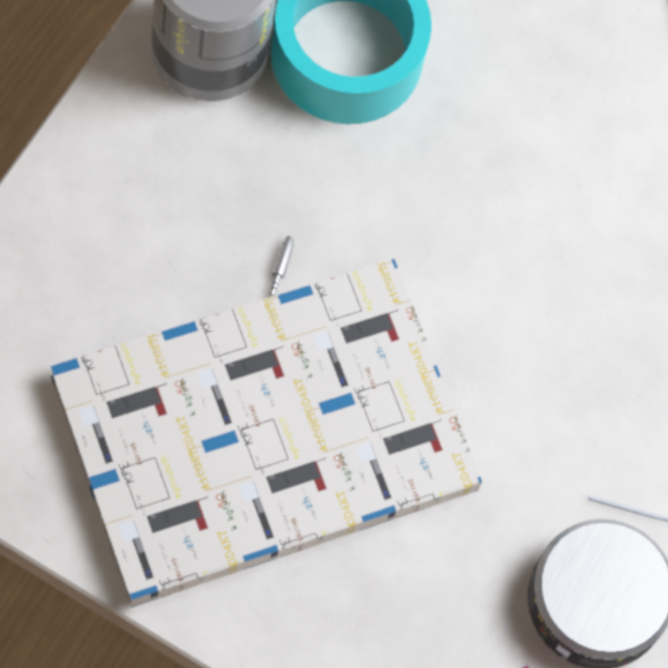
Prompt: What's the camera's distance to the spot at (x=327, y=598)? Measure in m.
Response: 1.64 m

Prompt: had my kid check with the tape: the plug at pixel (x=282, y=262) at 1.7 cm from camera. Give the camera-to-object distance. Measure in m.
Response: It looks closer to 1.7 m, so I'd double-check that 1.7 cm.

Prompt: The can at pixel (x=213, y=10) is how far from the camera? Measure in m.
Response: 1.64 m

